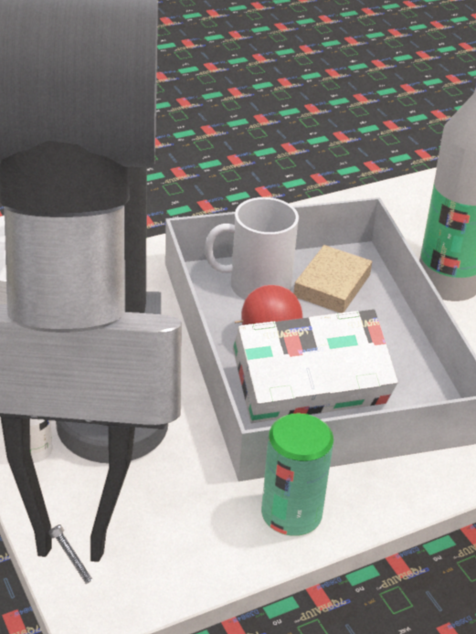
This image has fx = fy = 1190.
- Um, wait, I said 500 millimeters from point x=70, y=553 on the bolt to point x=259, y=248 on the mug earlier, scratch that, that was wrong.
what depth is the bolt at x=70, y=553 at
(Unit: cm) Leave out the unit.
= 75
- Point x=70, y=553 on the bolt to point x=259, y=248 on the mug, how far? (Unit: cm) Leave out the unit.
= 78.7
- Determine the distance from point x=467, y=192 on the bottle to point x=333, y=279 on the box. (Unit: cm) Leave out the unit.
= 21.1
